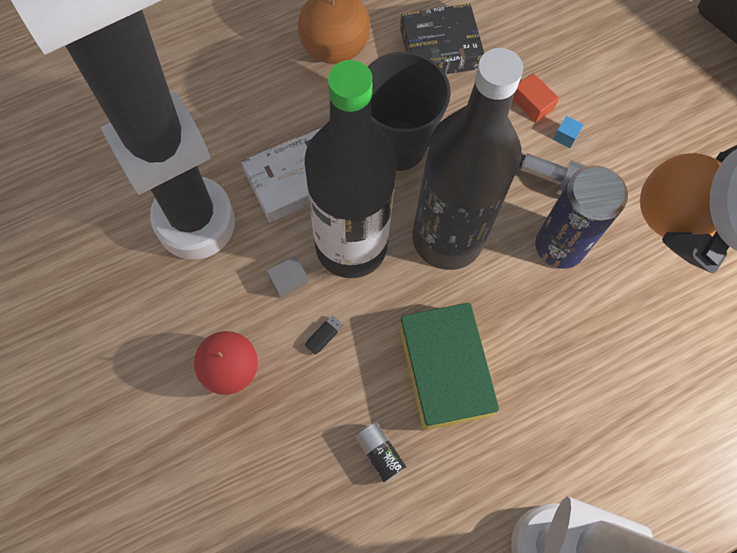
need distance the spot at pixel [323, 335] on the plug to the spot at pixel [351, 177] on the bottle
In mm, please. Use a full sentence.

The spot at pixel [323, 335] on the plug and the spot at pixel [351, 177] on the bottle are 214 mm apart.

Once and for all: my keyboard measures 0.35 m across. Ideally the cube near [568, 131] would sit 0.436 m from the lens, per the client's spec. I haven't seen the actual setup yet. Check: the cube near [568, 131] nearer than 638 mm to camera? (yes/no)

no

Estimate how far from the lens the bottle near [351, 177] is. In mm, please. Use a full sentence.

In camera coordinates, the bottle near [351, 177] has a depth of 589 mm.

